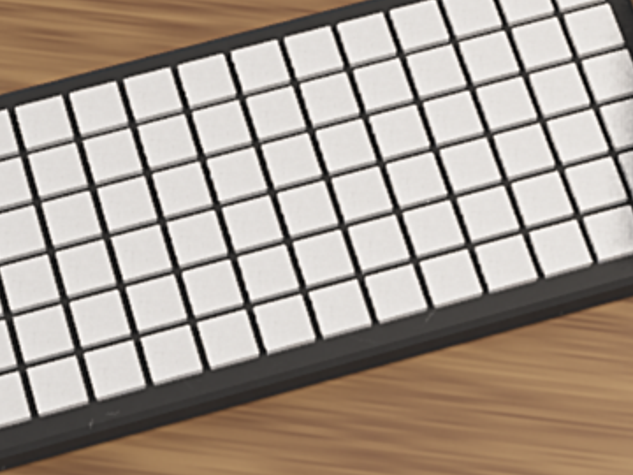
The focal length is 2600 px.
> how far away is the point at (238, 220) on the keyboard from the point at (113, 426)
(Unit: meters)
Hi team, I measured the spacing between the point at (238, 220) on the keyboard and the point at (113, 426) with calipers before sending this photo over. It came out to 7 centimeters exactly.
0.07
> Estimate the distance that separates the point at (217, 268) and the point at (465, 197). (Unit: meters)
0.074
